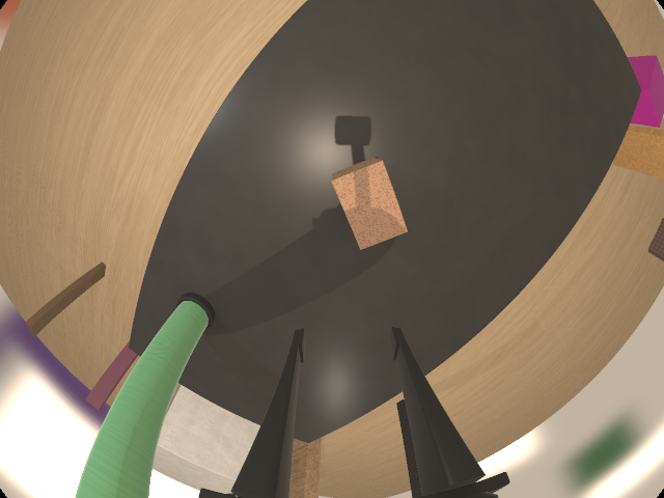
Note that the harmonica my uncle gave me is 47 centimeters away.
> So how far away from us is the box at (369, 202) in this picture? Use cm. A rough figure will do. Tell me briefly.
31 centimeters from the camera.
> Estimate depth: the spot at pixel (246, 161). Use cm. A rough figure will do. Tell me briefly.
Estimated at 37 centimeters.
